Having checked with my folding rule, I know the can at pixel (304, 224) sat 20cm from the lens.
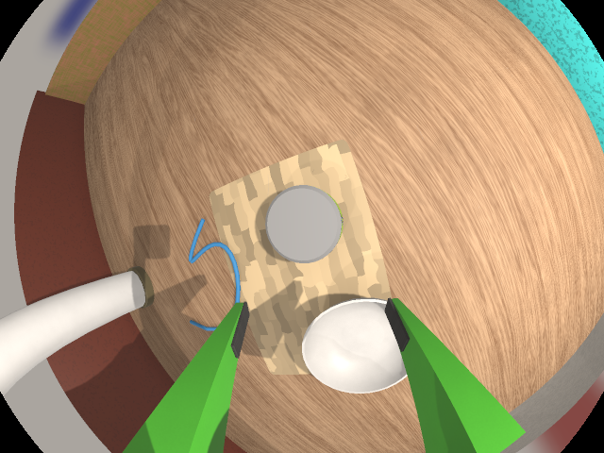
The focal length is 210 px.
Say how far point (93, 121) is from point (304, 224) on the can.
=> about 74.7cm
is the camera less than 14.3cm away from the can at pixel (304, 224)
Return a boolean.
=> false
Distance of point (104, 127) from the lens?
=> about 35.2cm
